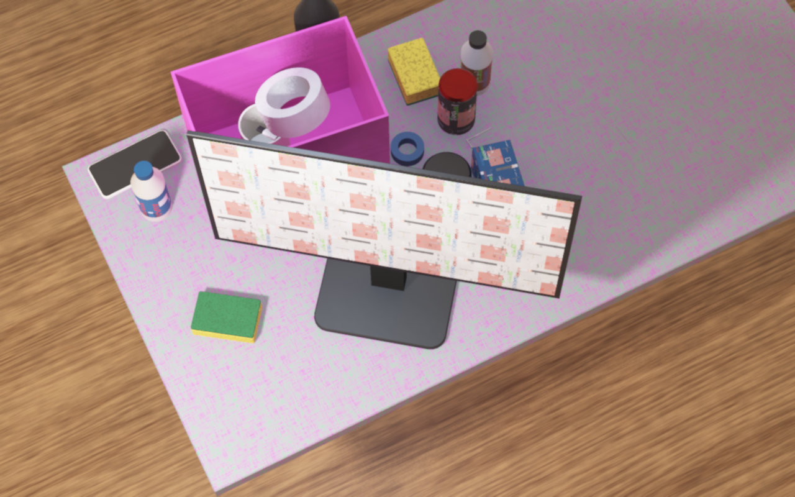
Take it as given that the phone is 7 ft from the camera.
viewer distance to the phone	7 ft.
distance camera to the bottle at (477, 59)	7 ft.
